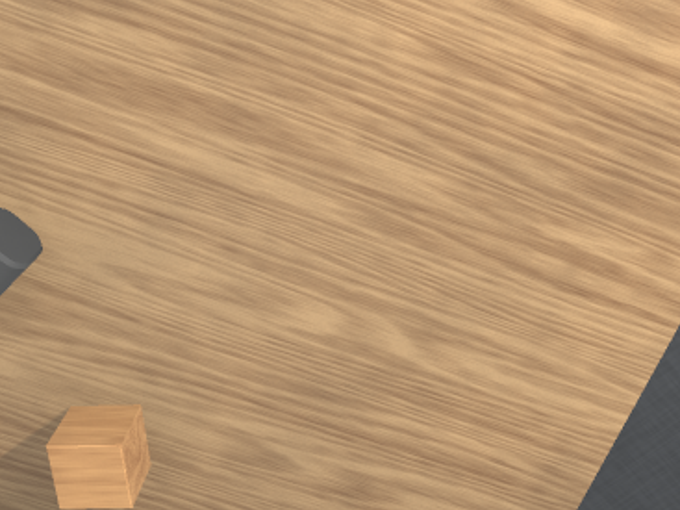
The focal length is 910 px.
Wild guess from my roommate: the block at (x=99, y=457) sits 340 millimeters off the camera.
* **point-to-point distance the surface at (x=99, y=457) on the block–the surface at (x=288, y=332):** 82 millimeters
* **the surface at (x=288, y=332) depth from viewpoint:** 346 millimeters
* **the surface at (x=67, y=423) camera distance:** 353 millimeters
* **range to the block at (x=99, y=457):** 339 millimeters
